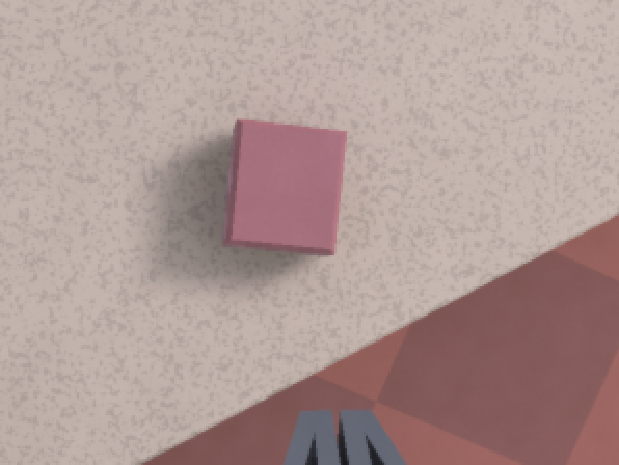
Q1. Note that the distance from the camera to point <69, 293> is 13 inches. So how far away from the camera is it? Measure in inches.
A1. 13 inches.

